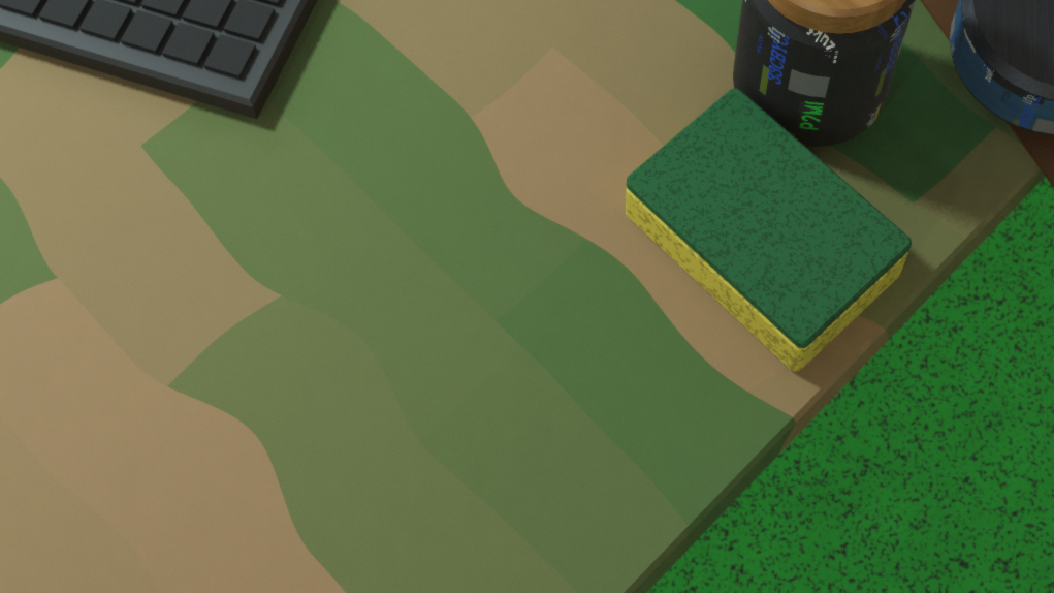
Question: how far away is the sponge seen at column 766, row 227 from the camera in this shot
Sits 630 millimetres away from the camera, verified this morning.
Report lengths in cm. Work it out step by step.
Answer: Depth ≈ 63.0 cm (given)
There's nothing to calculate: the depth is 63.0 cm.
